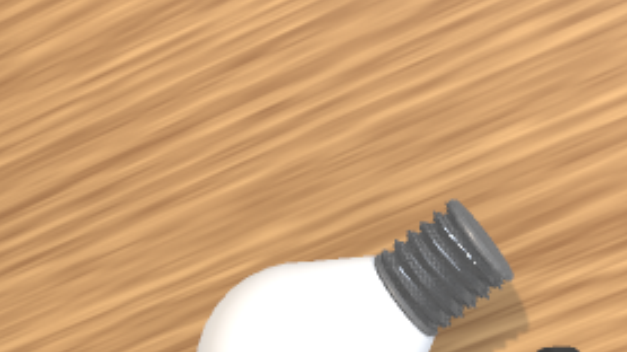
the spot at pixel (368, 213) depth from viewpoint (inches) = 12.5
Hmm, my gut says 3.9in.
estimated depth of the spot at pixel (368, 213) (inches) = 12.5
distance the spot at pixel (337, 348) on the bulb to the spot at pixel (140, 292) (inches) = 3.3
